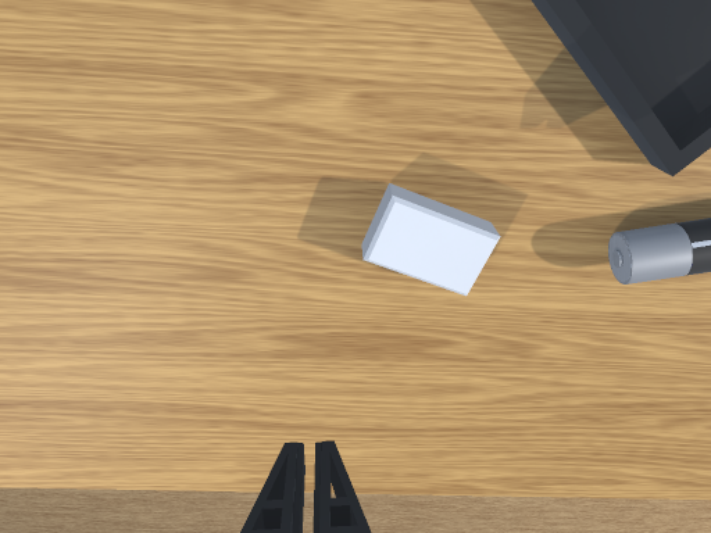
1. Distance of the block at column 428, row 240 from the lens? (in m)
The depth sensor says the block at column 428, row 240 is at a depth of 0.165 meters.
0.165 meters
